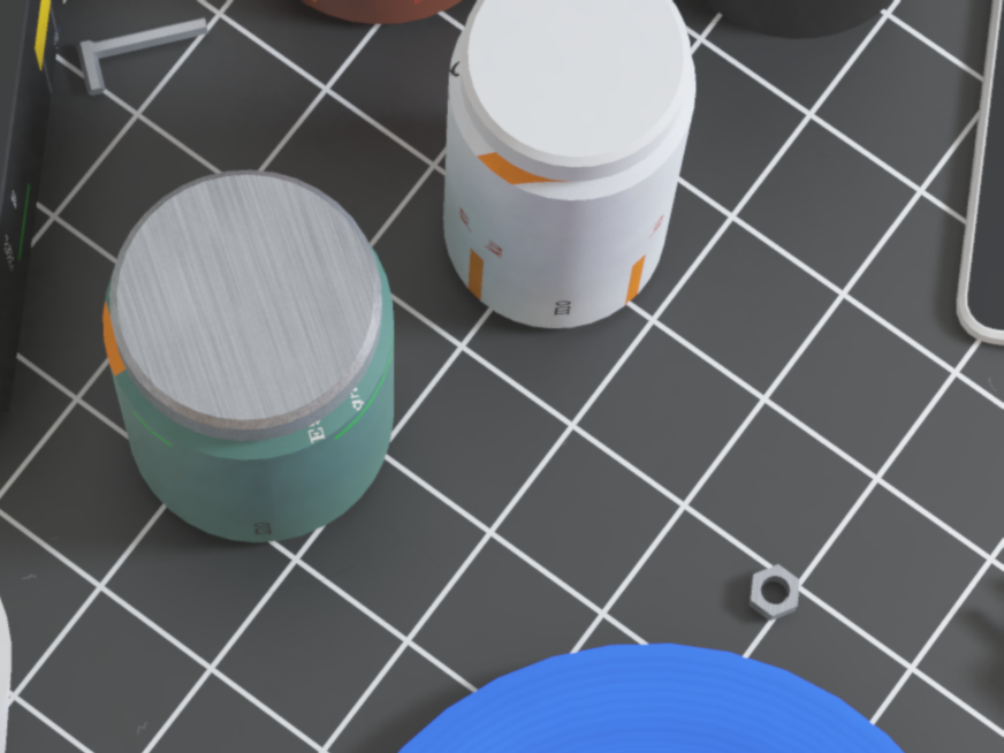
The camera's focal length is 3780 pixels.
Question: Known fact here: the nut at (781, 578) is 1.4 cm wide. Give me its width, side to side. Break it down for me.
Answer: Real span = 1.4 cm, as given
No estimate is needed, so the answer is 1.4 cm.
